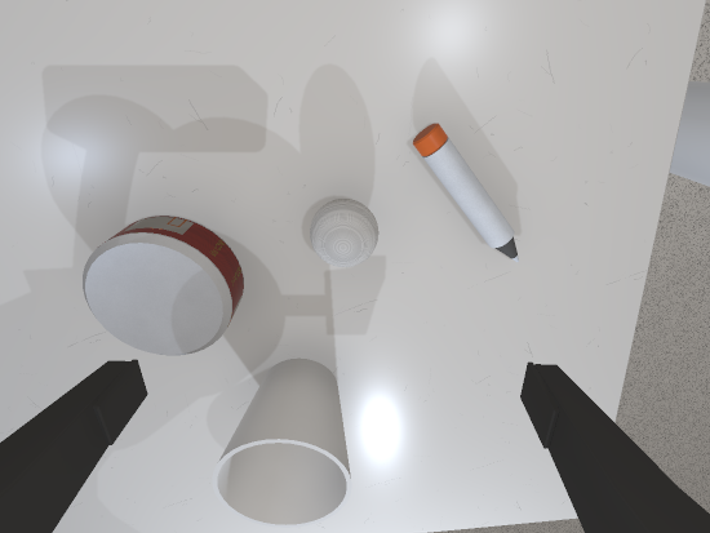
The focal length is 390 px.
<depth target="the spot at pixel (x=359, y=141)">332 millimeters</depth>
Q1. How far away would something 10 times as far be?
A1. 3320 millimeters.

